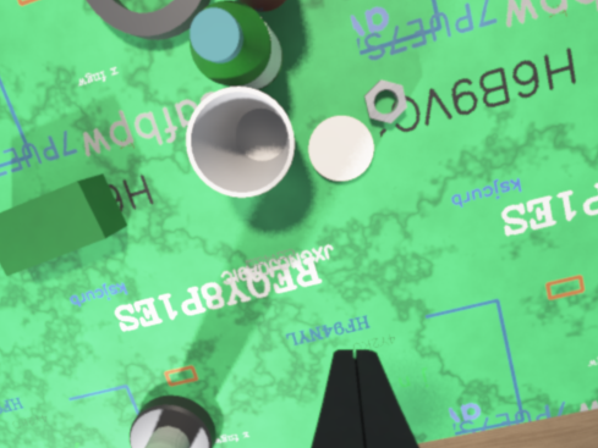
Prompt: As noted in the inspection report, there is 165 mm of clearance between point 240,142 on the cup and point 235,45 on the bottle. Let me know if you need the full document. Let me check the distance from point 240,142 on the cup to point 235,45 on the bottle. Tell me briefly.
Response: 165 mm, going by the figure you gave.

